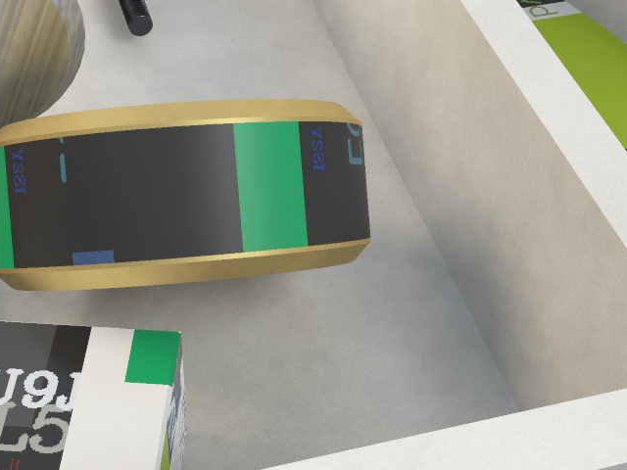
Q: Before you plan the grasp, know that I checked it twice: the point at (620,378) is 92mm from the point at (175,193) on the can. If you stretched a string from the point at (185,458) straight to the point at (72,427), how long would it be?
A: around 45mm
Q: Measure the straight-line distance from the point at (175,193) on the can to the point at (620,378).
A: 92mm
